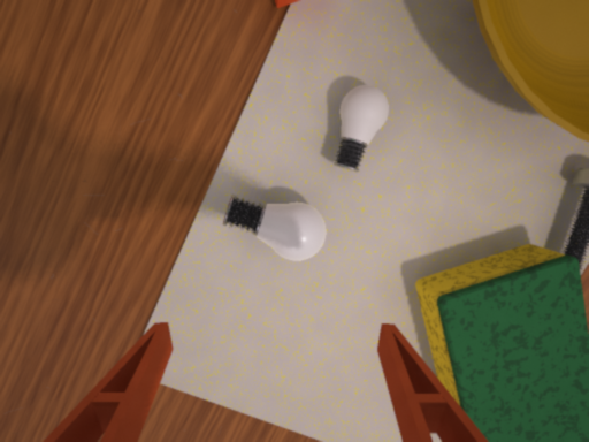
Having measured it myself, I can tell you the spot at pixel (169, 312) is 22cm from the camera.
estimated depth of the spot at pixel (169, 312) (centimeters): 22
